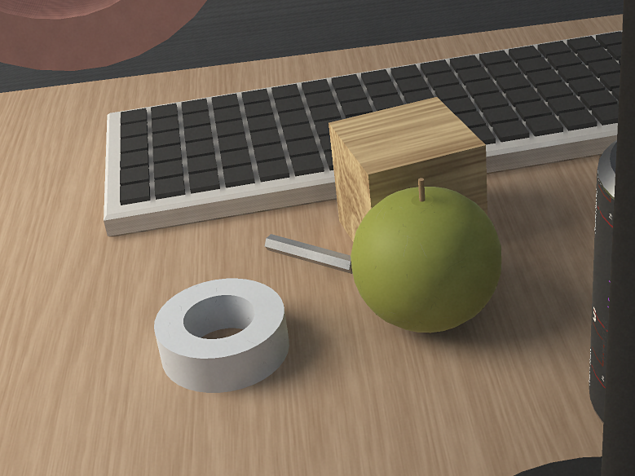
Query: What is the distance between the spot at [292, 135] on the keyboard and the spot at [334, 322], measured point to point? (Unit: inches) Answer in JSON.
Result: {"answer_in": 6.2}
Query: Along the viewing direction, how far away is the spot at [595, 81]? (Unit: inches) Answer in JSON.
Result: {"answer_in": 25.3}
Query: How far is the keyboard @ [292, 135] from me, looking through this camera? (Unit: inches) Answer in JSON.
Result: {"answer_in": 24.6}
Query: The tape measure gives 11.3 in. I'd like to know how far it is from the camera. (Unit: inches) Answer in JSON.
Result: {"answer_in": 11.3}
